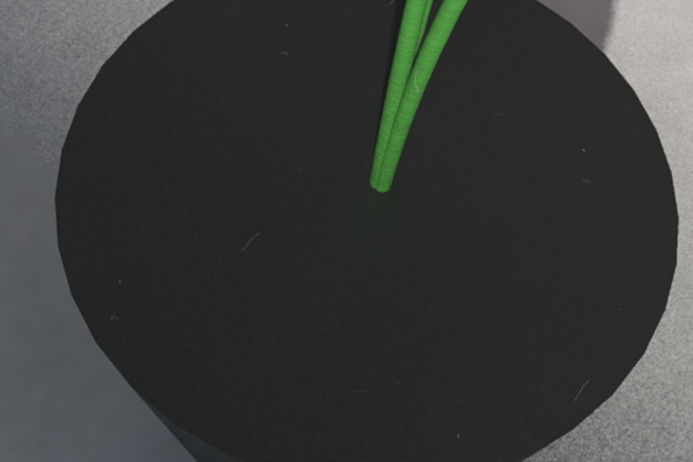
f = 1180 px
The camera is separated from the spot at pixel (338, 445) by 242 mm.
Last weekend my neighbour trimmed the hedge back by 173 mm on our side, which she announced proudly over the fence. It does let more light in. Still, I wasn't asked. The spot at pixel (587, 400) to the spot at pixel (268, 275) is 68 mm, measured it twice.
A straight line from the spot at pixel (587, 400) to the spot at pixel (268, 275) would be 68 mm long.
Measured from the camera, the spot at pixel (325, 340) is 232 mm away.
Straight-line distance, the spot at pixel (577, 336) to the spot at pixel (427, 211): 41 mm.
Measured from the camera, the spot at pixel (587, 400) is 229 mm away.
